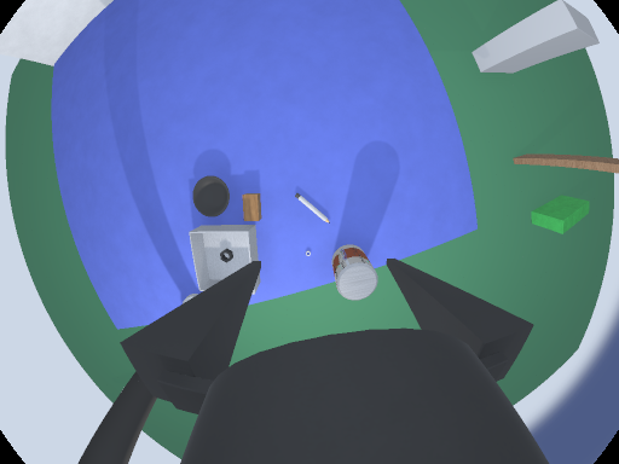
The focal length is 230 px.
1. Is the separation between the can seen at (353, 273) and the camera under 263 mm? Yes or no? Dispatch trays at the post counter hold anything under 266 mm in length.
no
